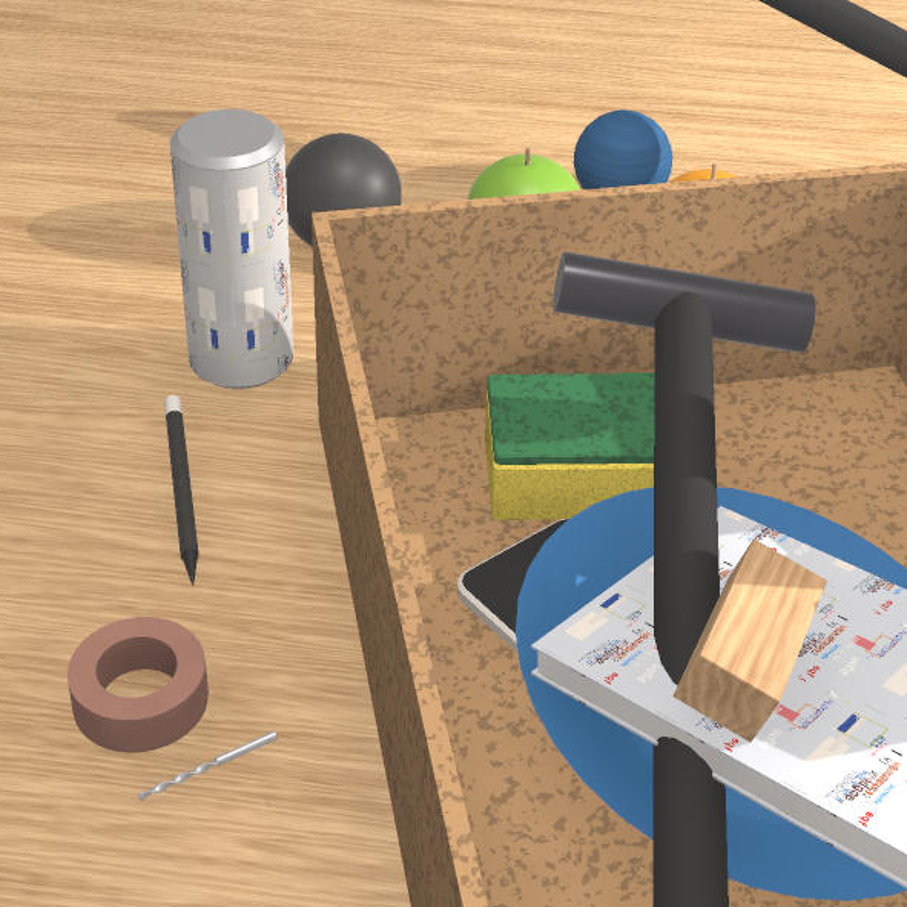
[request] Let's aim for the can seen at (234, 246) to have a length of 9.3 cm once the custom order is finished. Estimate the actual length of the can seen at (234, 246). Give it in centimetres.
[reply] 13.9
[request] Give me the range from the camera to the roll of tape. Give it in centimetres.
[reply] 65.7
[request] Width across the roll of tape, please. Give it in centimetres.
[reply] 5.3
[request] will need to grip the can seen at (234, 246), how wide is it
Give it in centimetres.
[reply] 5.1
